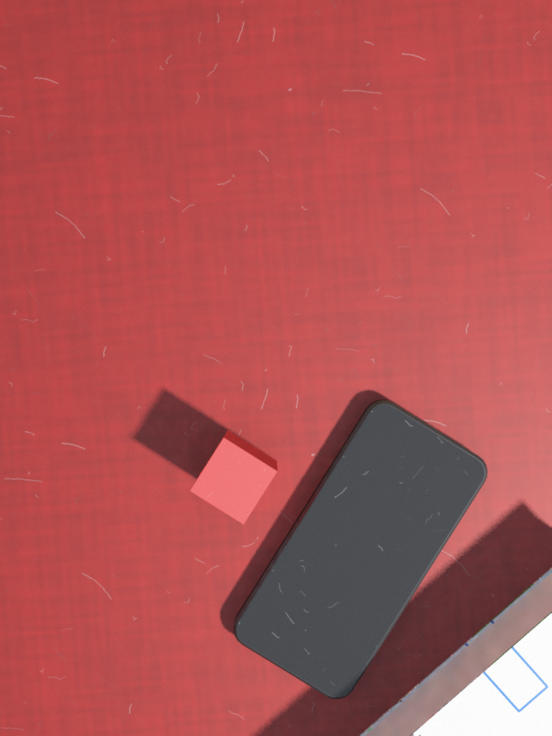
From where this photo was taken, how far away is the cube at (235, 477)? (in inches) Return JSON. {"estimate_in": 12.9}
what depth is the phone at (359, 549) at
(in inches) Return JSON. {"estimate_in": 13.8}
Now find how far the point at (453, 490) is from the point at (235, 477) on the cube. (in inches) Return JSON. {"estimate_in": 4.3}
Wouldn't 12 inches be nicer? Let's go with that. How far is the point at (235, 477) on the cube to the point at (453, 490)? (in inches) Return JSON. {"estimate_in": 4.3}
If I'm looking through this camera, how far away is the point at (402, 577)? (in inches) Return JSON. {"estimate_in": 13.8}
